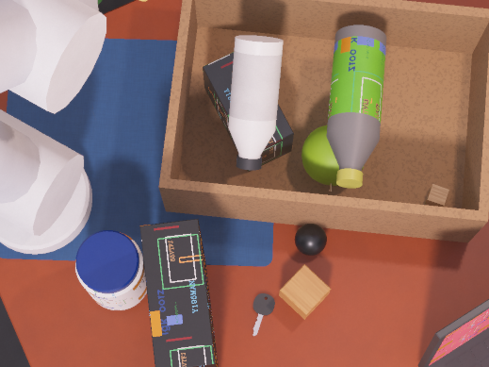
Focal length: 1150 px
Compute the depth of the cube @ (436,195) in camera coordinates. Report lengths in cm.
142 cm, roughly.

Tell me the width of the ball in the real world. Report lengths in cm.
4 cm, roughly.

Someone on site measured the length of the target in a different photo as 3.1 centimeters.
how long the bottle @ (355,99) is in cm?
19 cm or so.

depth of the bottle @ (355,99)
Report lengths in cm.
Its depth is about 133 cm.

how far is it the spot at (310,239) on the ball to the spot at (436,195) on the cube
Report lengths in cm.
I get 17 cm.

